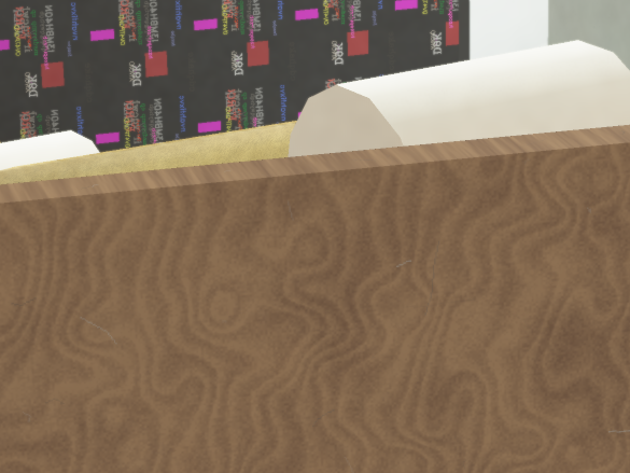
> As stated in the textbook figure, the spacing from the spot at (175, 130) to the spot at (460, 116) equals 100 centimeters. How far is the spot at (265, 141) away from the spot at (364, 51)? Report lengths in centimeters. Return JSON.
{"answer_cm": 89.6}
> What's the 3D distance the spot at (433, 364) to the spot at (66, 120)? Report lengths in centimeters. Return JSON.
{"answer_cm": 112.2}
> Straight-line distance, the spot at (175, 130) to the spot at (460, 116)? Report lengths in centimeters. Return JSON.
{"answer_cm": 100}
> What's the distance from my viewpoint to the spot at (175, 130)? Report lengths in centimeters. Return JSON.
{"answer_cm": 207.5}
